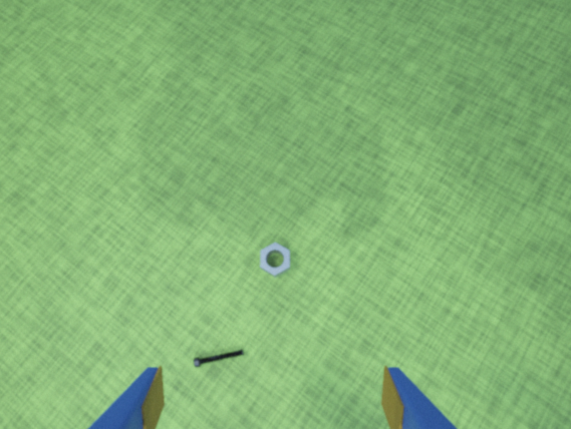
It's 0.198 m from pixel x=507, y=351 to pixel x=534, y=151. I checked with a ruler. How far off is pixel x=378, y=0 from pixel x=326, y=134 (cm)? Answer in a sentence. I get 18.7 cm.
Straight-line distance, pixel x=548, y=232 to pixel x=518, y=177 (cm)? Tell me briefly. Straight line: 5.9 cm.
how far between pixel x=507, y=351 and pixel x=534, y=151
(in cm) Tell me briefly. 19.8 cm, going by the figure you gave.
